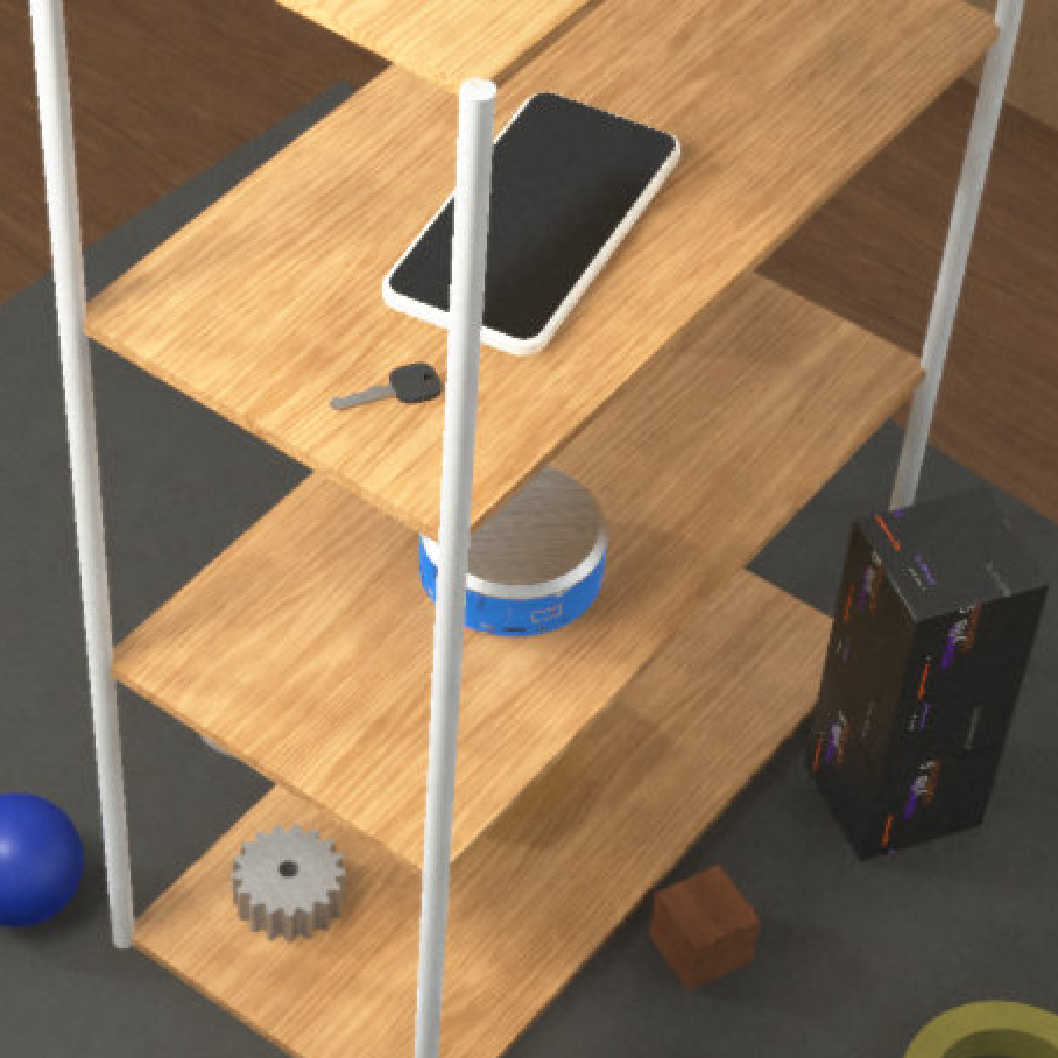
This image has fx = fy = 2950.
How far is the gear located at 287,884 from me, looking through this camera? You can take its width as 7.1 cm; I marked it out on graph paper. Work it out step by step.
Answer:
Real size ≈ 7.1 cm (your figure)
Edges: (234, 884), (343, 884)
Size in pixels = 343 - 234 = 109 px
Distance = focal length × real size / size in pixels = 2950 × 7.1 / 109 = 192.2 cm
